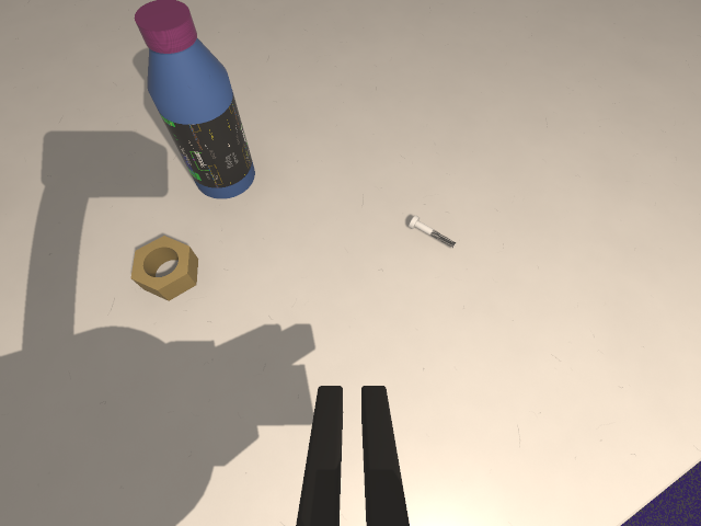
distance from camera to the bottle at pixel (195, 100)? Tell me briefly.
It's about 23.8 centimetres away.
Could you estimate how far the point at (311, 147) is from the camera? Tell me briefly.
That's 35.4 centimetres.
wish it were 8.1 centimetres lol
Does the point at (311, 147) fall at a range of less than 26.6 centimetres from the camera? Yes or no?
No
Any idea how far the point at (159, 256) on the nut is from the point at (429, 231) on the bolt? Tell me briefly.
About 20.9 centimetres apart.
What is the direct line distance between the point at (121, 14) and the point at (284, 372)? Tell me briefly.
Estimated: 45.2 centimetres.
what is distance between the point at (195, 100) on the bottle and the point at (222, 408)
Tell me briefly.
Looks like 19.7 centimetres.
